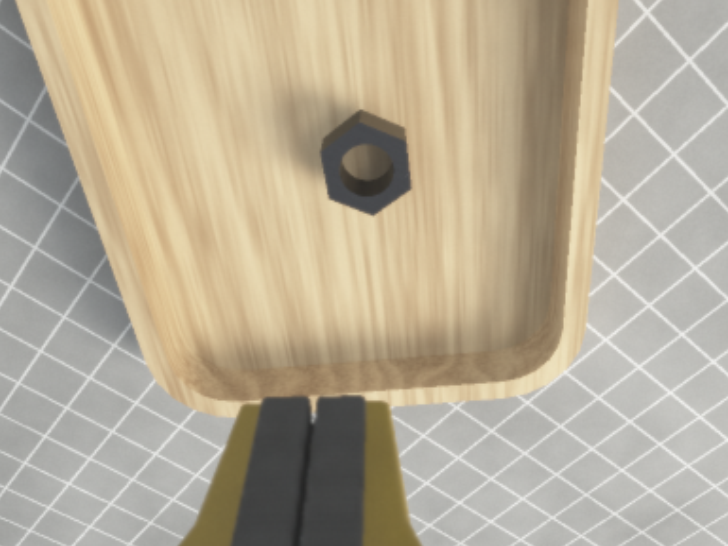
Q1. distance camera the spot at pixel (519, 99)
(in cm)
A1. approximately 20 centimeters

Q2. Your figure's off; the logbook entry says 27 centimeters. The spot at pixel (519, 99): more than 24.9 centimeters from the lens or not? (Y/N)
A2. Y

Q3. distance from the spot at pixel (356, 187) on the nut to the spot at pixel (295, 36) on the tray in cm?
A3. approximately 6.3 centimeters

